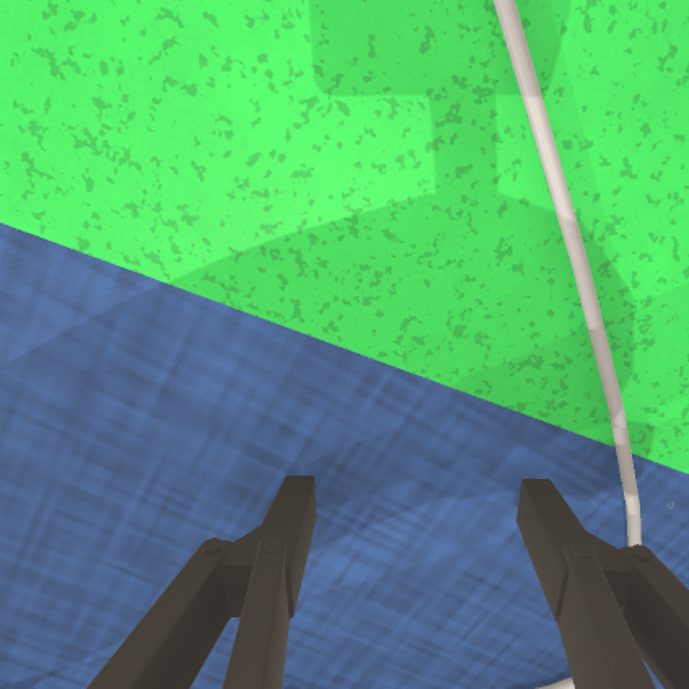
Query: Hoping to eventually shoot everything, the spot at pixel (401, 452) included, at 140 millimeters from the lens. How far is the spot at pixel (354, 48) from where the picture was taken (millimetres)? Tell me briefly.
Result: Approximately 105 mm.
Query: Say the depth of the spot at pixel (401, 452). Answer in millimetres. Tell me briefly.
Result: Somewhere near 143 mm.
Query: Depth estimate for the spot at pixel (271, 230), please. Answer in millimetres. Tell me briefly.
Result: It's 121 mm away.
